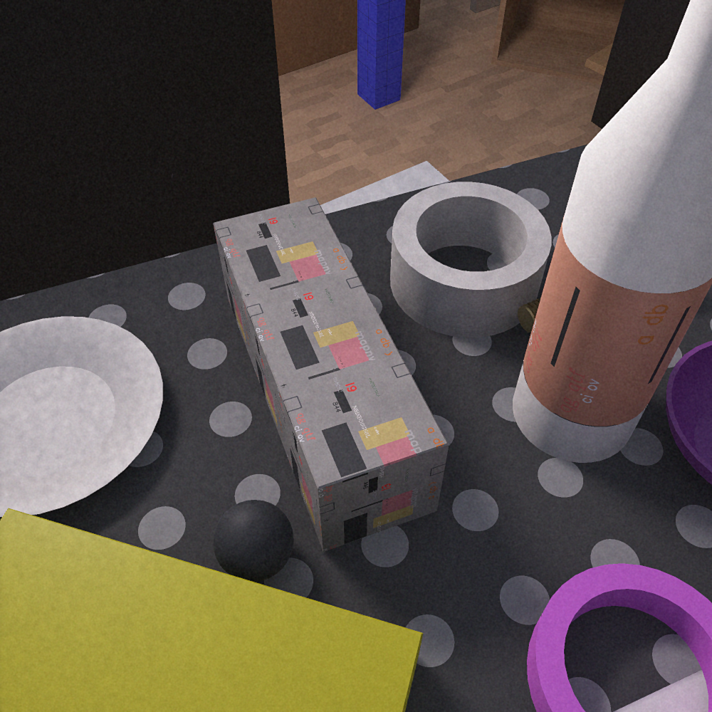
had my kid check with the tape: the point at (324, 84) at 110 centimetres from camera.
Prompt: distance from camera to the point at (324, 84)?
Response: 110 centimetres

